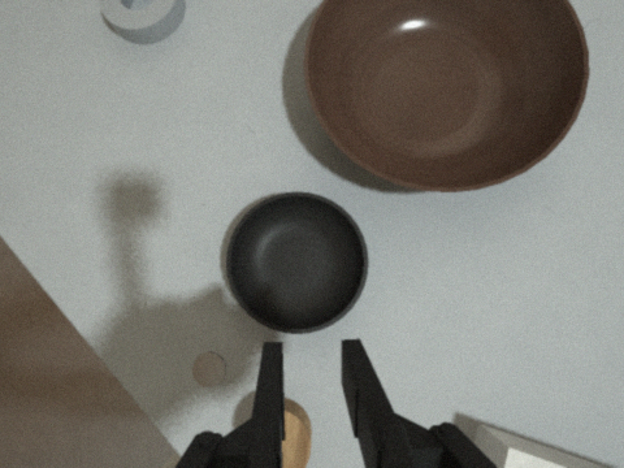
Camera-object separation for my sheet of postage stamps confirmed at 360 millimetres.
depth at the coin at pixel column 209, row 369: 271 millimetres
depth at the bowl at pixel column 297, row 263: 280 millimetres
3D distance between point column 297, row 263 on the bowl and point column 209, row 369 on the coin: 98 millimetres
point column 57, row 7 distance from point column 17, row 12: 37 millimetres
